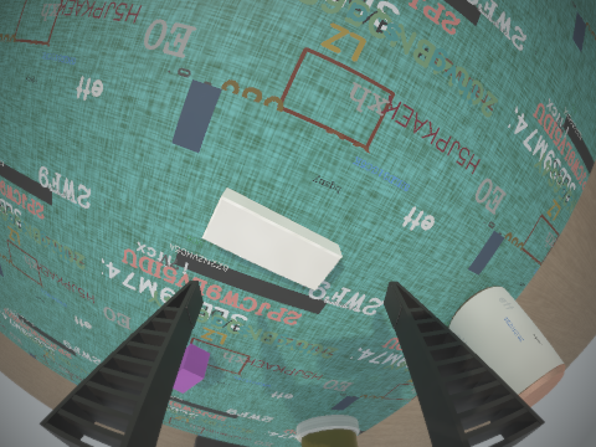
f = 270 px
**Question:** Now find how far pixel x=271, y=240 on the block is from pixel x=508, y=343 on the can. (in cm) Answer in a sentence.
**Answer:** Taking depth into account, pixel x=508, y=343 on the can and pixel x=271, y=240 on the block are 19.5 cm apart.

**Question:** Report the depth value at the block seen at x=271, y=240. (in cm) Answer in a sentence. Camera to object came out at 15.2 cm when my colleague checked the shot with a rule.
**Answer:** The camera depth at the block seen at x=271, y=240 is 15.2 cm.

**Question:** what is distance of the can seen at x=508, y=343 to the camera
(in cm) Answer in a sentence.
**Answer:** The camera sees the can seen at x=508, y=343 at a depth of 14.6 cm.

